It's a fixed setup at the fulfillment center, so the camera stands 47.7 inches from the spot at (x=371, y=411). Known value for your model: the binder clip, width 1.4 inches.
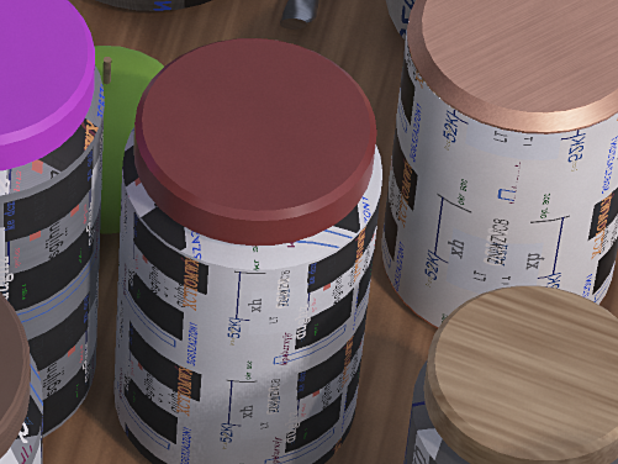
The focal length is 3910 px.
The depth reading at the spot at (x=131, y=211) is 43.9 inches.
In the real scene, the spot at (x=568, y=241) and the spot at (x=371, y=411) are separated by 3.2 inches, point to point.
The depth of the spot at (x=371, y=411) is 47.7 inches.
